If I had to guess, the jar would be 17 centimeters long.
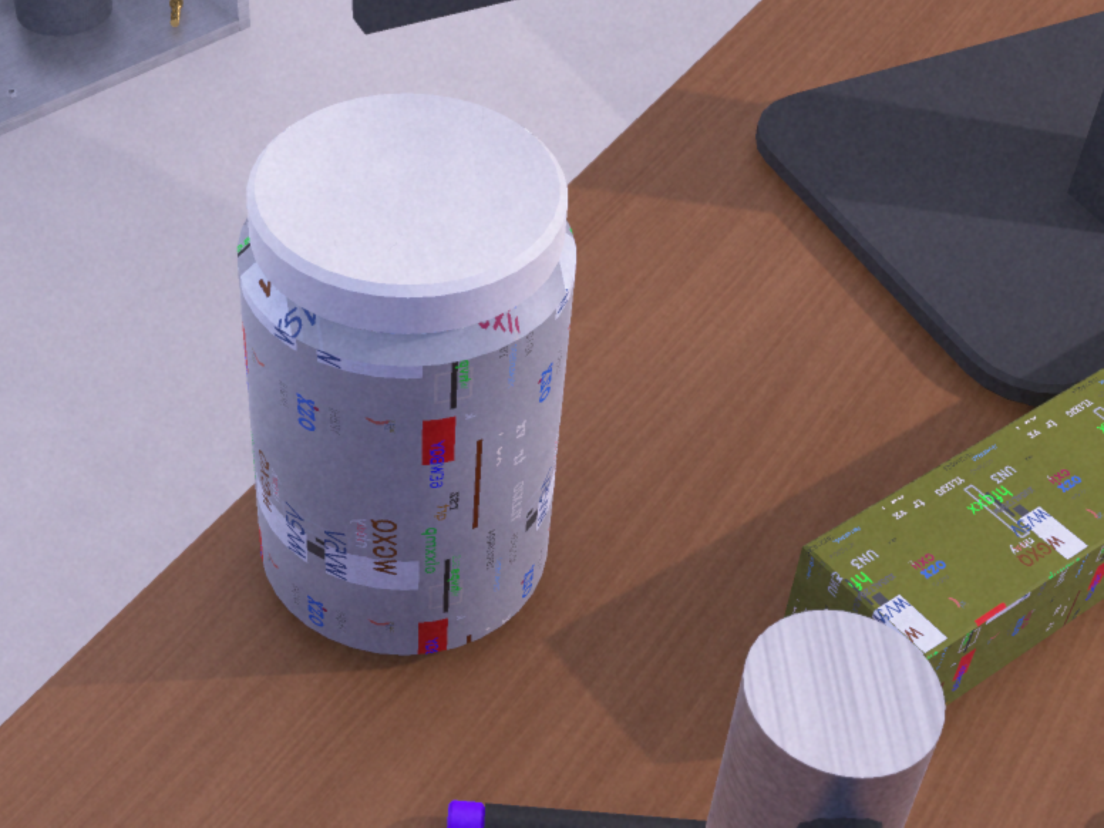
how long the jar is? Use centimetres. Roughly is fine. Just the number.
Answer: 15
